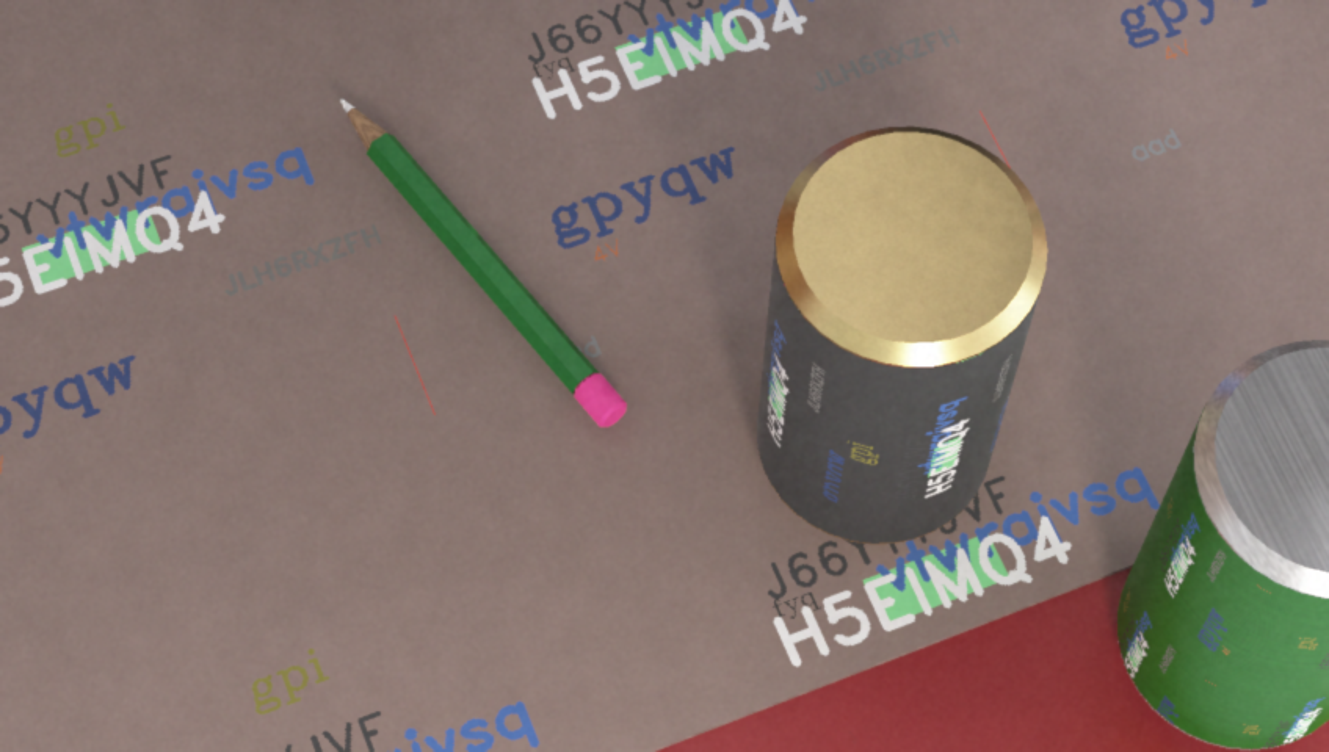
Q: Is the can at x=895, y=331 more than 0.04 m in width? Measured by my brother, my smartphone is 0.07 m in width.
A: Yes
